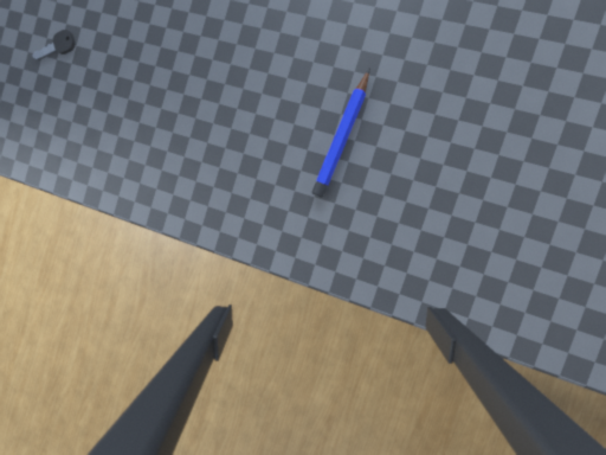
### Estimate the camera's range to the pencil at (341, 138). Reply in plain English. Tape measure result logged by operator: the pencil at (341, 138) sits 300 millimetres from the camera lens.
Measured from the camera, the pencil at (341, 138) is 300 millimetres away.

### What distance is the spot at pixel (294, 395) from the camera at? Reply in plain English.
The spot at pixel (294, 395) sits 1475 millimetres from the camera.

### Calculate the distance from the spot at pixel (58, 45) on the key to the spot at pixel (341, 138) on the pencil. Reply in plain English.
From the spot at pixel (58, 45) on the key to the spot at pixel (341, 138) on the pencil it is 342 millimetres.

